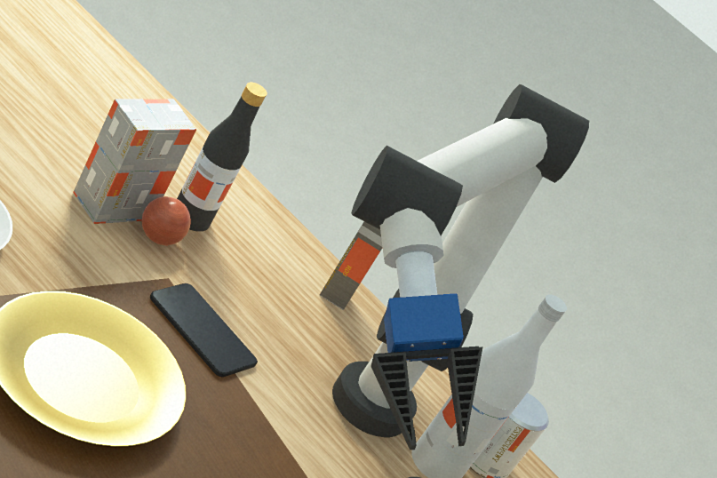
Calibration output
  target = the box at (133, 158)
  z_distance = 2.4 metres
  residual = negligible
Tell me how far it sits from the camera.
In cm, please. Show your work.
Depth ≈ 240.0 cm (given)
No estimate is needed, so the answer is 240.0 cm.
